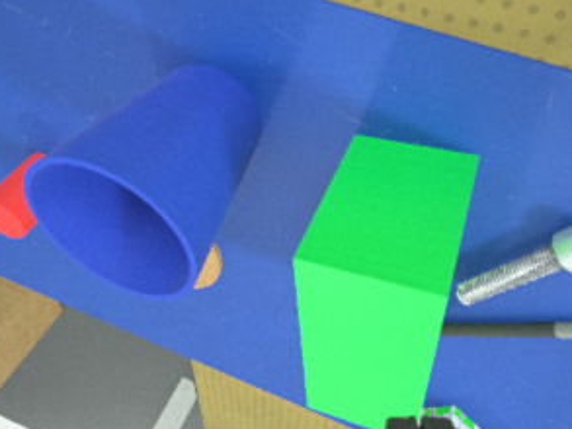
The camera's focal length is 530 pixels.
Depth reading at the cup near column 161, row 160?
0.191 m
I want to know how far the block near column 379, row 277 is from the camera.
0.181 m
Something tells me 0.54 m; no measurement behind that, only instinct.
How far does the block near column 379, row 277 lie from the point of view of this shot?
0.181 m
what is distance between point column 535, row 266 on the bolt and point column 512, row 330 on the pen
0.061 m
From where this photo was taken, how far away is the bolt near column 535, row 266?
0.234 m
